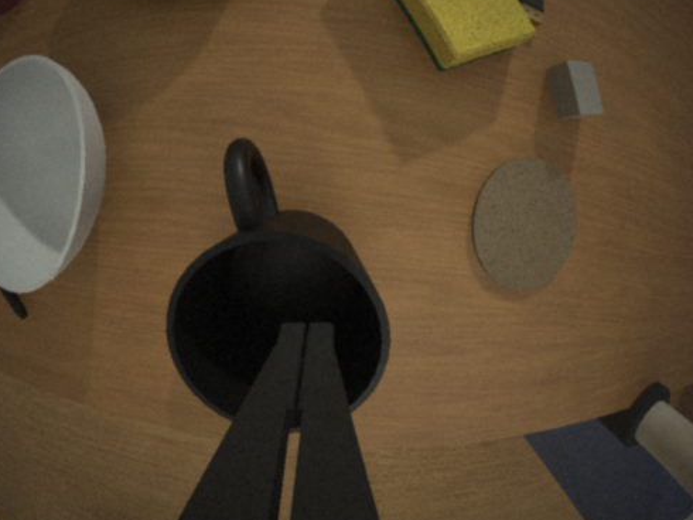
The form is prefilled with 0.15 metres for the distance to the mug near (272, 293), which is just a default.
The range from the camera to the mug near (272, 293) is 0.19 metres.
